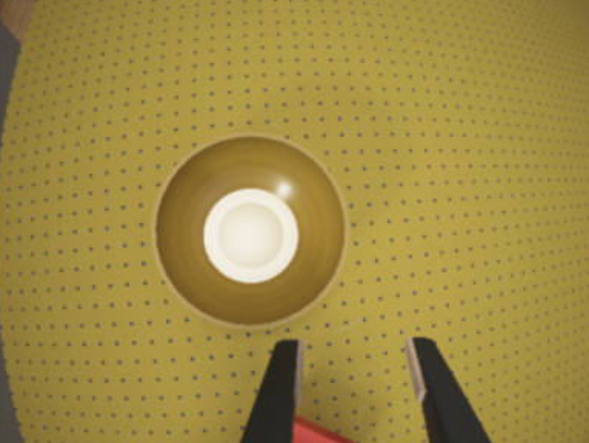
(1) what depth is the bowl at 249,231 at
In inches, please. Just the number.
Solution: 9.5
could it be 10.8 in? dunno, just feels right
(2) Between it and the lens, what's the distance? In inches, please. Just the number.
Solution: 9.5
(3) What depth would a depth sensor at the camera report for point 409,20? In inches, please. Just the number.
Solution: 11.4
